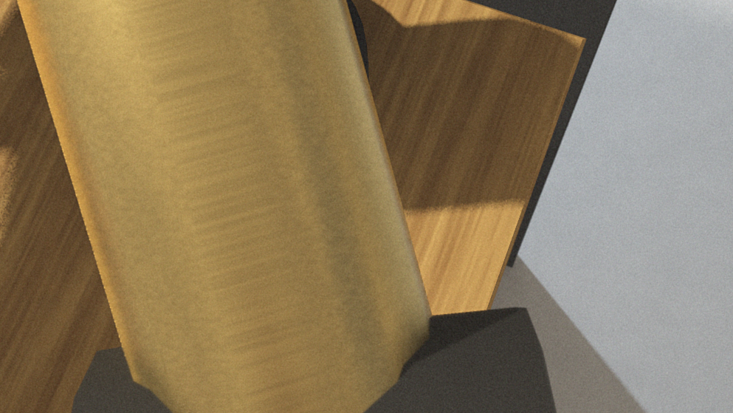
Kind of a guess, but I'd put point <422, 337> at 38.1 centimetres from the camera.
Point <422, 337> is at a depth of 23.9 centimetres.
